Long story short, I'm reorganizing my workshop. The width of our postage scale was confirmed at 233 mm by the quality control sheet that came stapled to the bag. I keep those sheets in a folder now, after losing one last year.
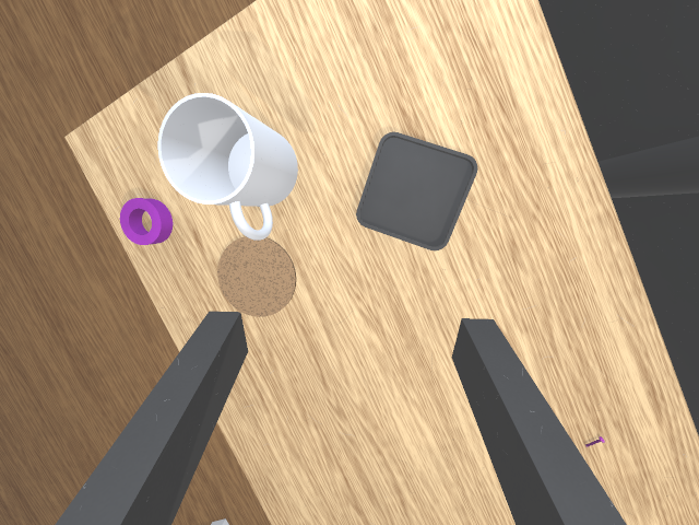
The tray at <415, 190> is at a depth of 312 mm.
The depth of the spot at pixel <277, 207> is 343 mm.
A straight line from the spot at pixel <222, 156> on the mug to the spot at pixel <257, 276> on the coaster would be 141 mm long.
